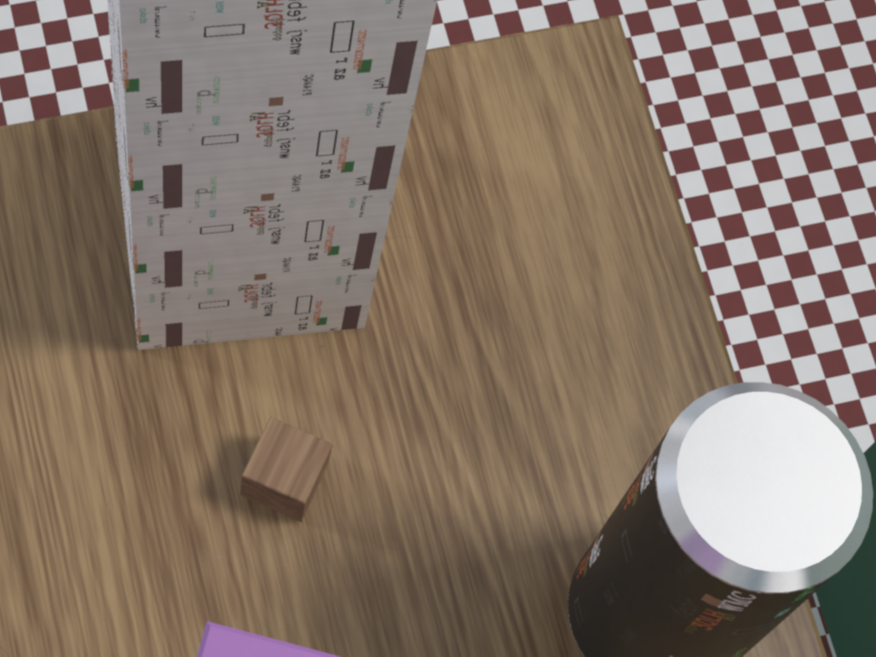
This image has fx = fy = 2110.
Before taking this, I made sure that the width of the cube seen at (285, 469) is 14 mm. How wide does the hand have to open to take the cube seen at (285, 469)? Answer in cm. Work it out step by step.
Actual span ≈ 1.4 cm (your figure)
Answer: 1.4 cm
